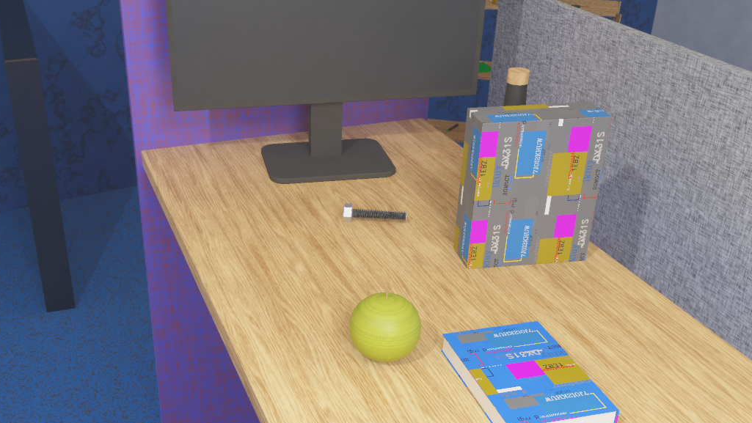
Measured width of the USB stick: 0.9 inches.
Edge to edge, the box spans 7.2 inches.
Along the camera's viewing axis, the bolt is 52.8 inches out.
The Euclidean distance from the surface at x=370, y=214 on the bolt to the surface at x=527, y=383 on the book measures 18.4 inches.
